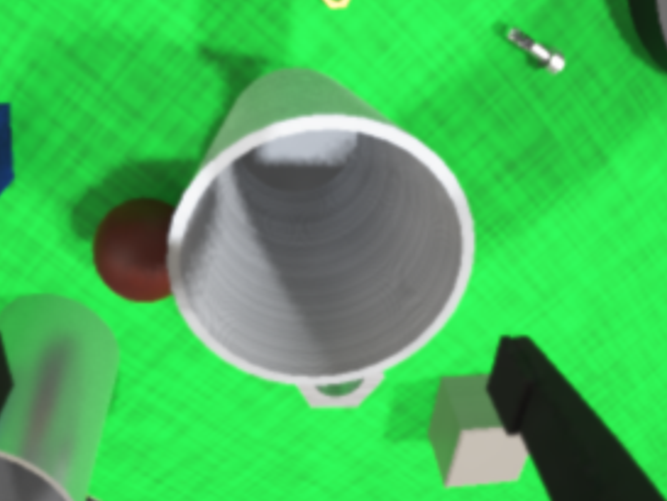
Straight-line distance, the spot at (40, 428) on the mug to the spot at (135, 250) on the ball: 7.6 cm.
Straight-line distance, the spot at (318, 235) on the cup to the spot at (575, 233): 13.7 cm.
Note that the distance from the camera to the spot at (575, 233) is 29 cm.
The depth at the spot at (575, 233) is 29 cm.
